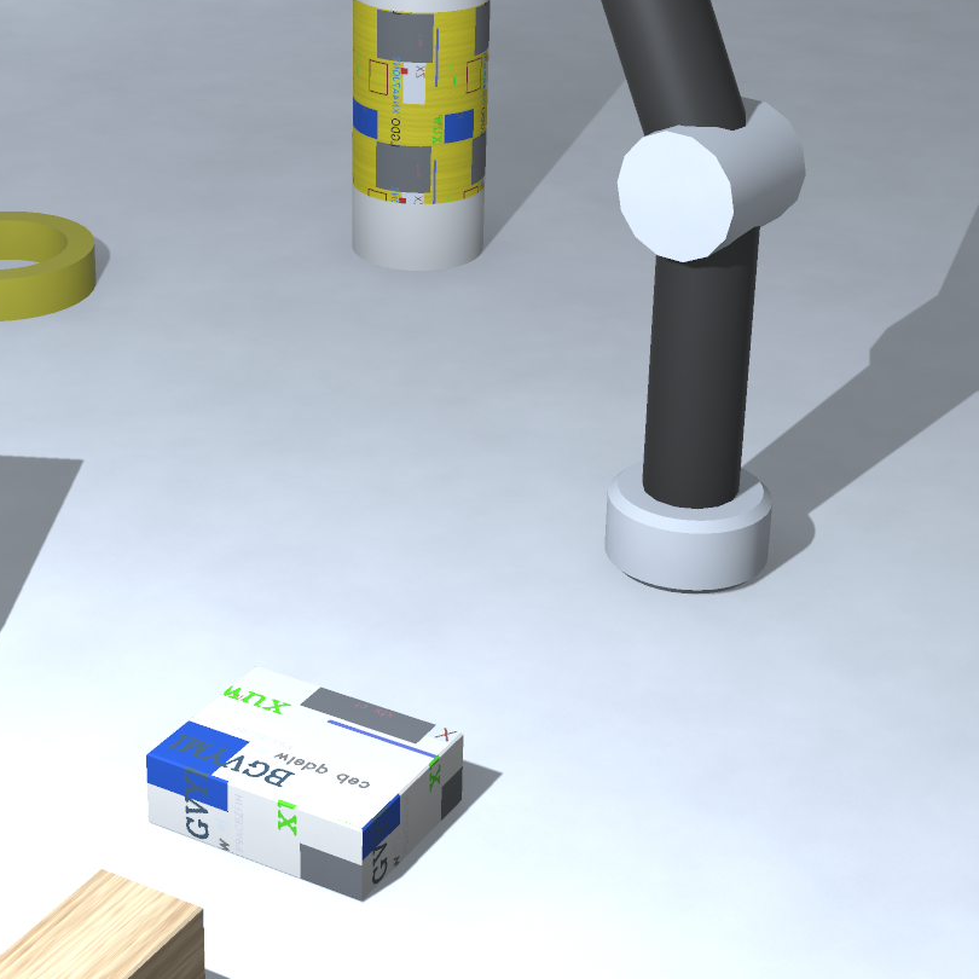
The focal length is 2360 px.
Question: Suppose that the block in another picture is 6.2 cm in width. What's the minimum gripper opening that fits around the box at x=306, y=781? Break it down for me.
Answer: Distance from the camera: about 84.1 cm
Opposite edges: (169, 736), (435, 825)
Apparent size = sqrt((435 - 169)^2 + (825 - 736)^2) = 280 px
True size = distance from the camera * apparent size / focal length = 84.1 * 280 / 2360 = 10.0 cm
